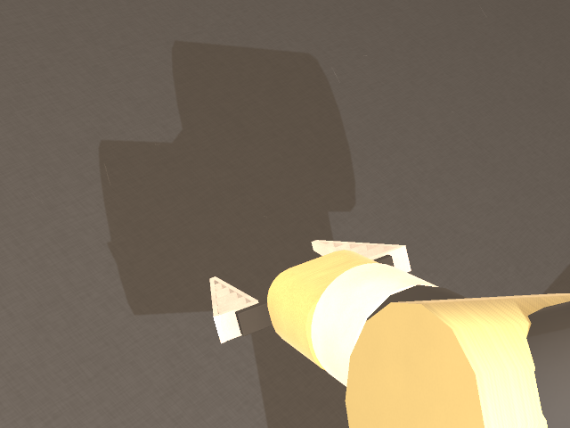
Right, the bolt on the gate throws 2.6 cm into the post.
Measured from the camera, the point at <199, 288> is 81.9 cm away.
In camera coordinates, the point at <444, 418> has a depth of 37.9 cm.
